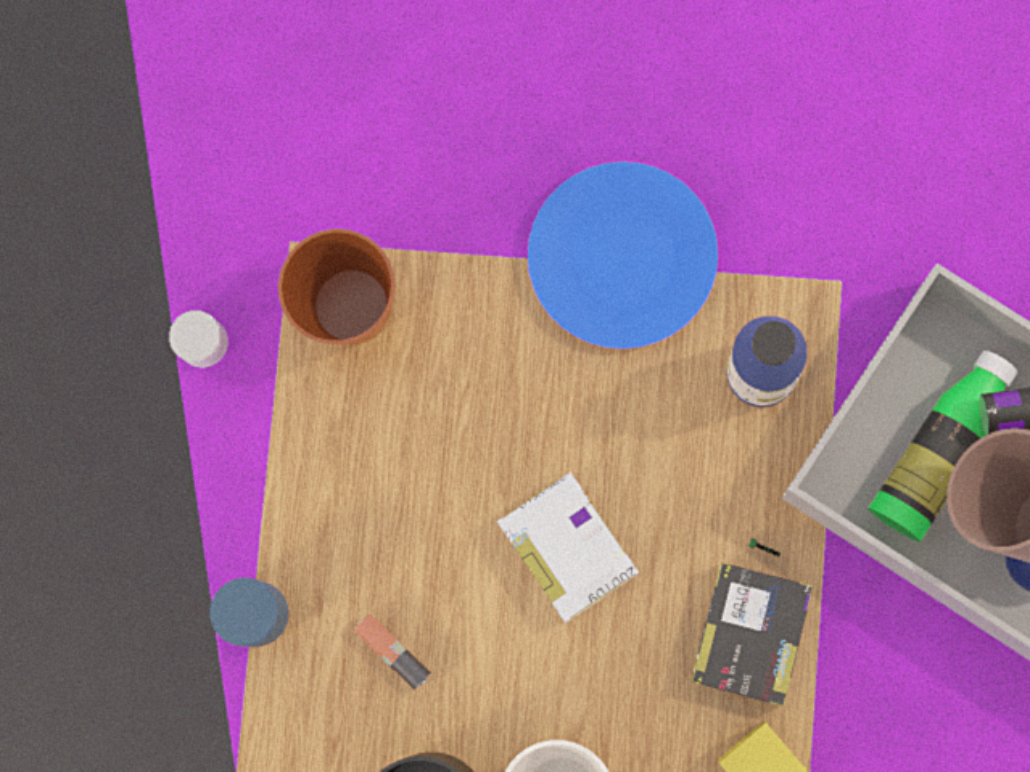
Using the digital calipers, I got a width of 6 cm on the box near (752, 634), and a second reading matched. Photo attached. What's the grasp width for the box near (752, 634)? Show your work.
Real size ≈ 6.0 cm (from the question)
So the width is 6.0 cm.
